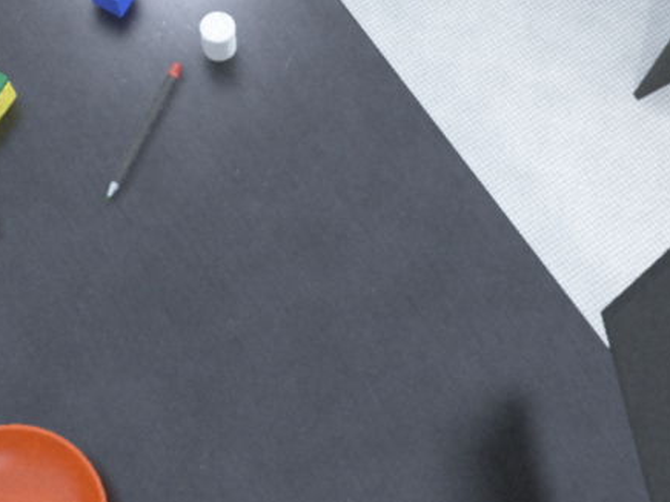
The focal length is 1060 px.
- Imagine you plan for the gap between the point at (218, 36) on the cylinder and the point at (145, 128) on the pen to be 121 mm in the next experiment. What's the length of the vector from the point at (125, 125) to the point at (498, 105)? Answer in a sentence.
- The 3D distance between the point at (125, 125) and the point at (498, 105) comes to 1029 mm.
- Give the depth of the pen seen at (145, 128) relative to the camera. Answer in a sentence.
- Along the camera's viewing axis, the pen seen at (145, 128) is 840 mm out.
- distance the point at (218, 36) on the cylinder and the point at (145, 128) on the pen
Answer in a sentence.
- Measured point to point, the point at (218, 36) on the cylinder and the point at (145, 128) on the pen are 94 mm apart.
